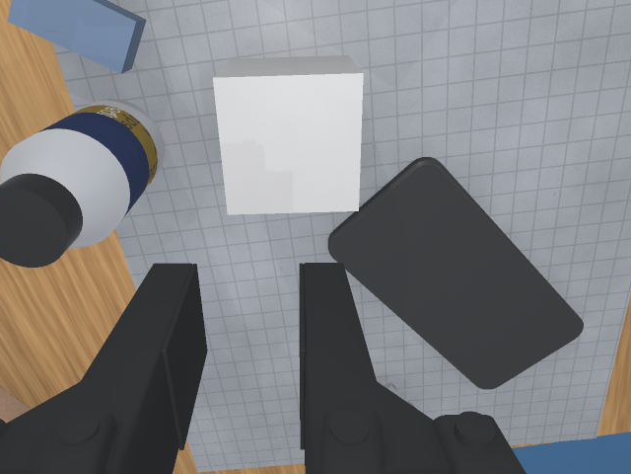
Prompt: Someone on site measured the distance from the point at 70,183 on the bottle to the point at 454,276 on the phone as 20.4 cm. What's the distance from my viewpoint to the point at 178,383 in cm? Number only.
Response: 8

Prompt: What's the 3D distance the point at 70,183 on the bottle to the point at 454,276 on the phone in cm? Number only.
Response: 20.4

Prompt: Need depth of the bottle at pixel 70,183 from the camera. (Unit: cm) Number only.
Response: 16.3

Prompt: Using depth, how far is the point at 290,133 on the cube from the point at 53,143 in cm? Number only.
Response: 8.7

